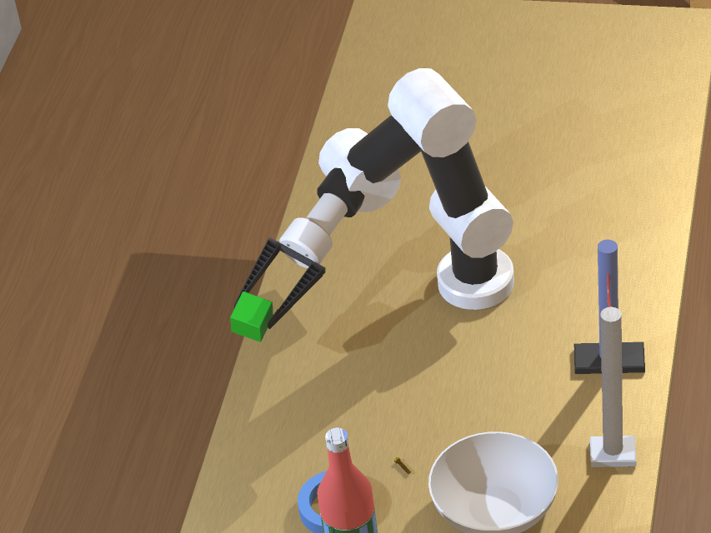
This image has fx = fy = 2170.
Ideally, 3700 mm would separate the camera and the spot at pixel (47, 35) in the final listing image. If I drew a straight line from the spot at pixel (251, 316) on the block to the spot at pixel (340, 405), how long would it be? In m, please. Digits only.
0.21
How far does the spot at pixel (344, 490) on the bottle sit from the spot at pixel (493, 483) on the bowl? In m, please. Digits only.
0.34
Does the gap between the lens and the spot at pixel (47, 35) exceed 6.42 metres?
no
